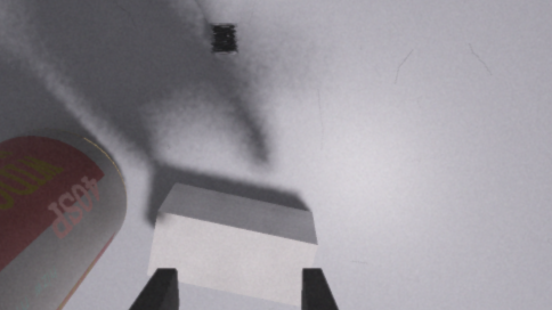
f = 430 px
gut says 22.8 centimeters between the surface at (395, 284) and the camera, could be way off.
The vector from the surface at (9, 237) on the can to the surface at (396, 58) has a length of 15.7 centimeters.
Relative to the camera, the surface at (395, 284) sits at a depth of 22 centimeters.
